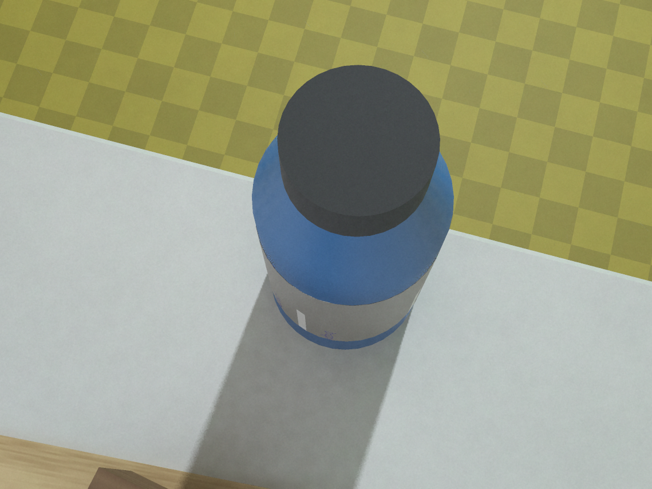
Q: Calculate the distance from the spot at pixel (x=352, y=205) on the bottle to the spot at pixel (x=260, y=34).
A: About 0.969 metres
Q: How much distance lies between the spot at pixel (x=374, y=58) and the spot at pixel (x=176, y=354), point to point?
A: About 0.871 metres
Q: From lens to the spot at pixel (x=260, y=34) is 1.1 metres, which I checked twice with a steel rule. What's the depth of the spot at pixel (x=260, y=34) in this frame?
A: 1.1 metres
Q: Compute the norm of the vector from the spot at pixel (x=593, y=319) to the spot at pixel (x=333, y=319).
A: About 0.092 metres
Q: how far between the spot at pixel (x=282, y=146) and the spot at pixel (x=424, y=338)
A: About 0.115 metres
